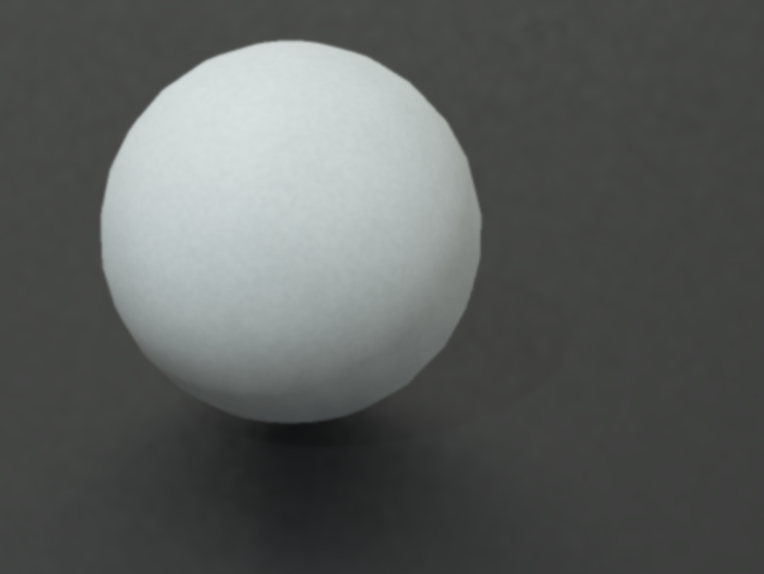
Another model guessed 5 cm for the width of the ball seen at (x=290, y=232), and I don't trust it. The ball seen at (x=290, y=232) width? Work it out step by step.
Distance from the camera ≈ 34.5 cm
Edges: (153, 100), (426, 362)
Size in the image = √((426 − 153)² + (362 − 100)²) = 378 px
Focal length ≈ 3140 px
Real size = distance from the camera × size in the image / focal length = 34.5 × 378 / 3140 = 4.2 cm
